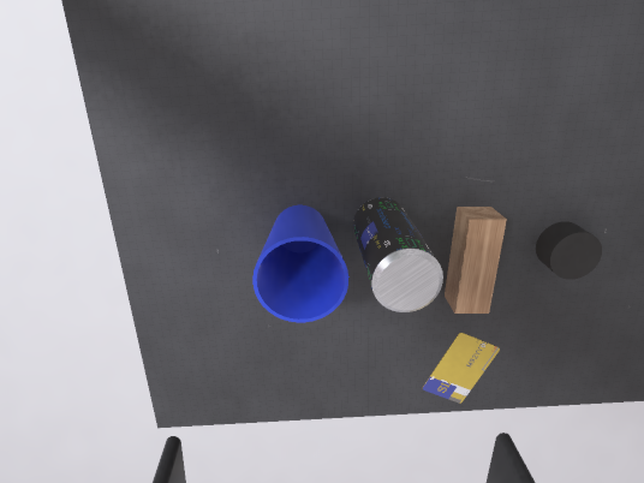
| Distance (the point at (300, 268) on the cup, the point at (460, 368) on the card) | 9 inches |
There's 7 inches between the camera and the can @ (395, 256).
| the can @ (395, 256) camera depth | 7 inches |
